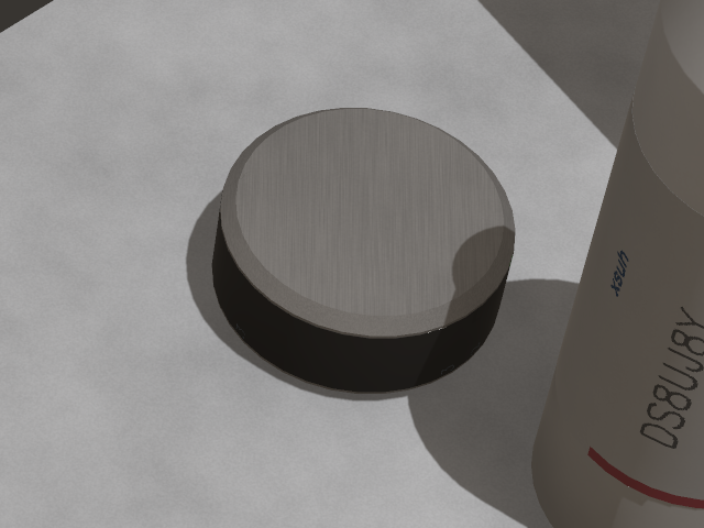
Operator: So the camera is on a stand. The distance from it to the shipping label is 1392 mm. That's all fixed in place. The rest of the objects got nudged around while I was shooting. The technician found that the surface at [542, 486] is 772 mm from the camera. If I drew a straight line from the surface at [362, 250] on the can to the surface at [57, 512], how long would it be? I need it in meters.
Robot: Roughly 0.099 meters
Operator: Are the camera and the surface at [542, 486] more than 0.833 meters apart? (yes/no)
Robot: No
